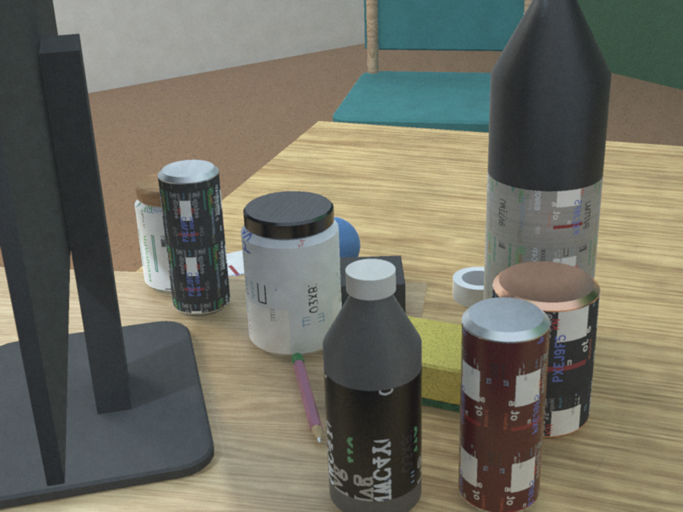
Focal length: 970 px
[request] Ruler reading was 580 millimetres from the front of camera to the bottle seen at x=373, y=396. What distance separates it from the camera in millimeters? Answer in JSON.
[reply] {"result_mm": 580}
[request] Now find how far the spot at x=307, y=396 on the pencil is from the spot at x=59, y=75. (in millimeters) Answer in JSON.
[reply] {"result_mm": 294}
